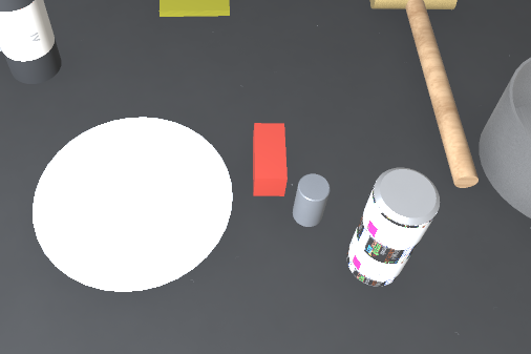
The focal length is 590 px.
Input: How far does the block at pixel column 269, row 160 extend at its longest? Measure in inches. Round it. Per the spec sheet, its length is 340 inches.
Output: I think there's been a mix-up: it looks like 3 inches, not 340 inches.
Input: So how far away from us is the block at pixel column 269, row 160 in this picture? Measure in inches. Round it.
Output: 24 inches
